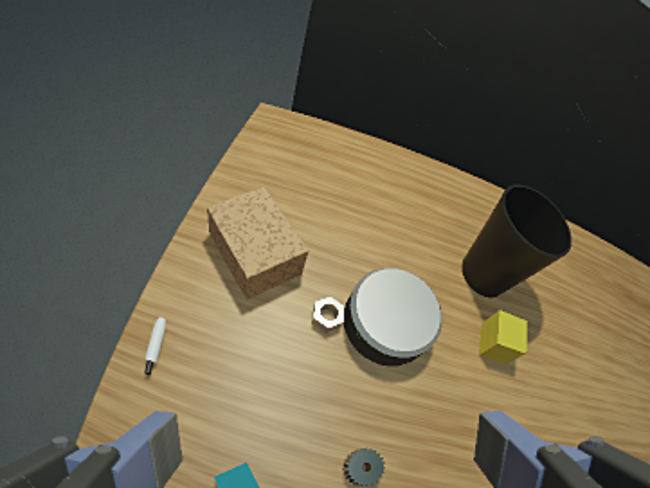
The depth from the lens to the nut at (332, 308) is 33.4 cm.
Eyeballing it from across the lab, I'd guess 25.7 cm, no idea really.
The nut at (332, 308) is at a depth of 33.4 cm.
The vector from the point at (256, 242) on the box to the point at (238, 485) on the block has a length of 19.2 cm.
